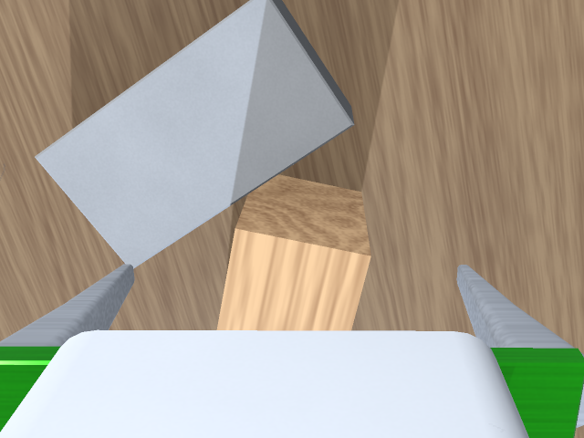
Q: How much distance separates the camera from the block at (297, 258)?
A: 177 mm
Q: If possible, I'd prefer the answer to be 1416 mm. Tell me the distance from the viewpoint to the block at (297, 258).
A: 177 mm
